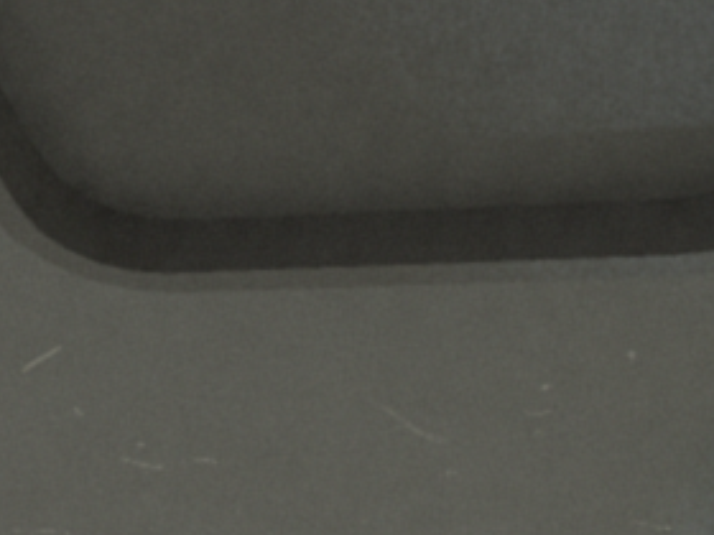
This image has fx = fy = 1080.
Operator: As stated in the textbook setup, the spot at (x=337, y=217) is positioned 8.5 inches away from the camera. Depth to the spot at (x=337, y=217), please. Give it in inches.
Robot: The camera is 8.5 inches from the spot at (x=337, y=217).
